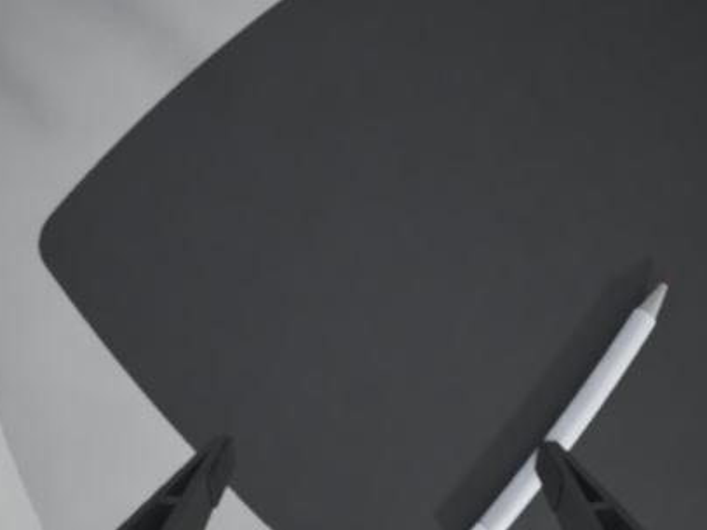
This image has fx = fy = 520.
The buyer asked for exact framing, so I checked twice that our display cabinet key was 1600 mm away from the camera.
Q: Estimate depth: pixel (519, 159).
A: Roughly 211 mm
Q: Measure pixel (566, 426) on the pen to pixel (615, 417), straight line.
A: Roughly 28 mm
